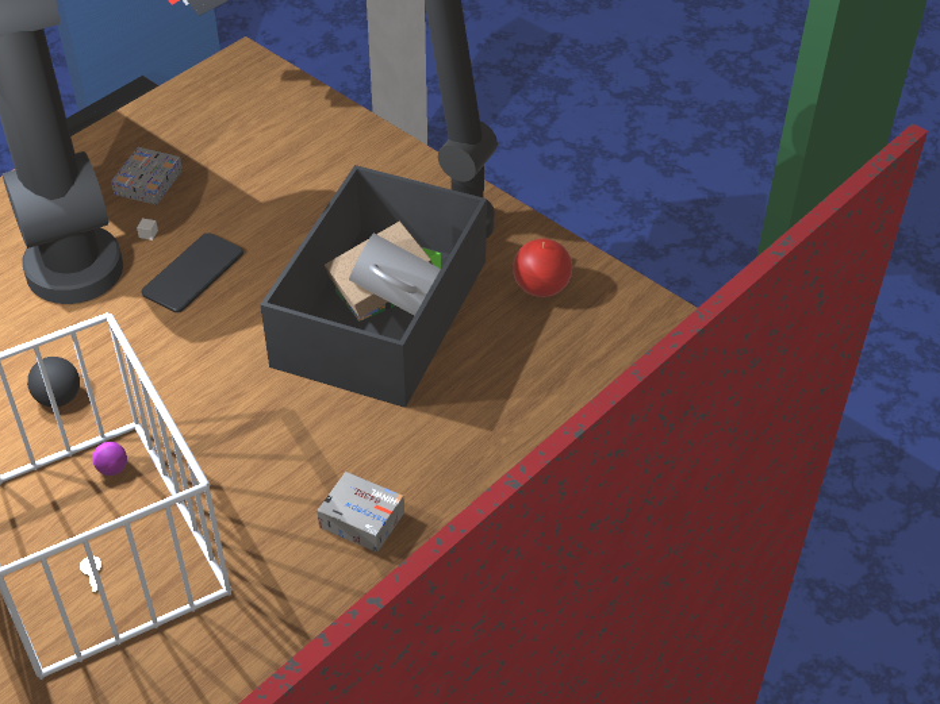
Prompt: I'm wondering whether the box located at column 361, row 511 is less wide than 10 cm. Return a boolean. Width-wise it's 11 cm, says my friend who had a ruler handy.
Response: False.

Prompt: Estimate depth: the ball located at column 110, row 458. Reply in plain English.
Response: Measured from the camera, the ball located at column 110, row 458 is 227 cm away.

